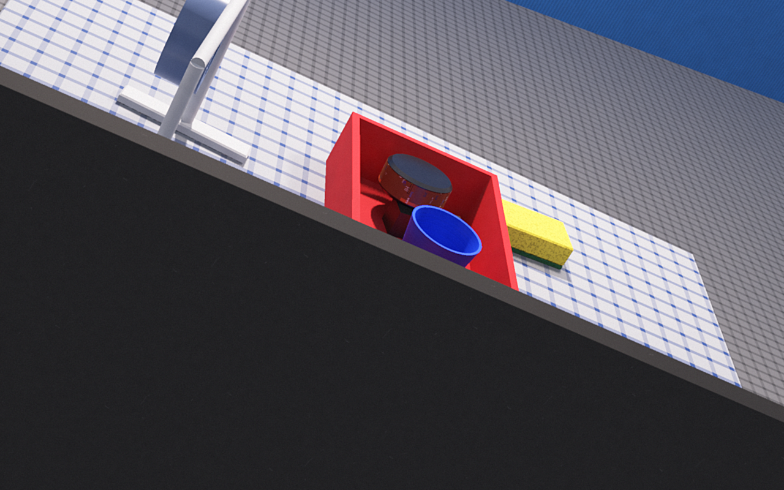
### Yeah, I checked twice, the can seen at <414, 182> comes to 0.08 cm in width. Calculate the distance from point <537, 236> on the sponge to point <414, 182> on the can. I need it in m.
0.21 m

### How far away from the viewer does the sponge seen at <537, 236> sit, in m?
1.71 m

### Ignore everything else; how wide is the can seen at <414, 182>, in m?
About 0.08 m, going by the photo. Is 0.08 cm a typo?

